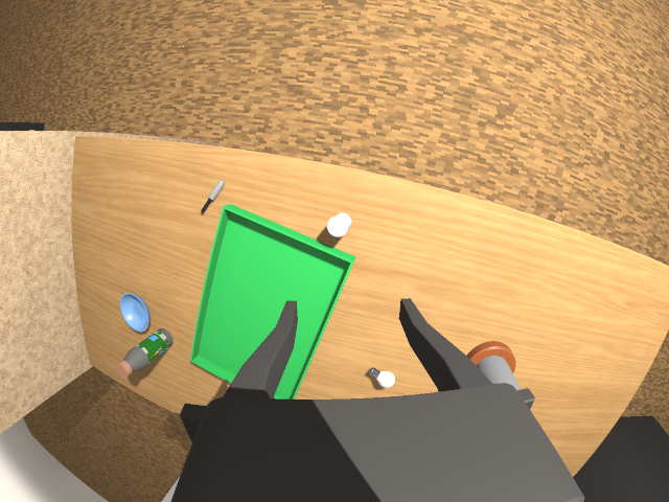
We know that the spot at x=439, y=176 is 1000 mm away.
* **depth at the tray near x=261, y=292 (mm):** 478
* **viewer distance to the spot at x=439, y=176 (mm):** 1000
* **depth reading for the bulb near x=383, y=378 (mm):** 455
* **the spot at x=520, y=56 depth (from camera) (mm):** 835
